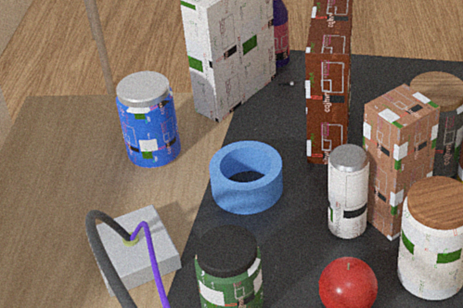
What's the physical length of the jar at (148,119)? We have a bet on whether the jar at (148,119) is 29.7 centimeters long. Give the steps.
Depth ≈ 109.5 cm
Edges: (140, 71), (156, 167)
Size in pixels = sqrt((156 - 140)^2 + (167 - 71)^2) = 97 px
Focal length ≈ 720 px
Real size = depth * size in pixels / focal length = 109.5 * 97 / 720 = 14.8 cm
